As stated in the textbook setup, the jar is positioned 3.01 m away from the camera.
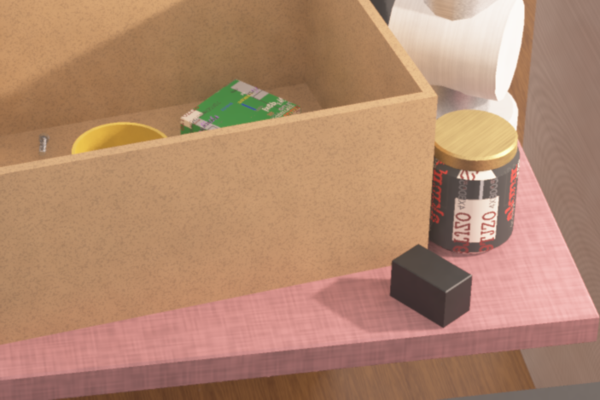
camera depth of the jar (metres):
3.01
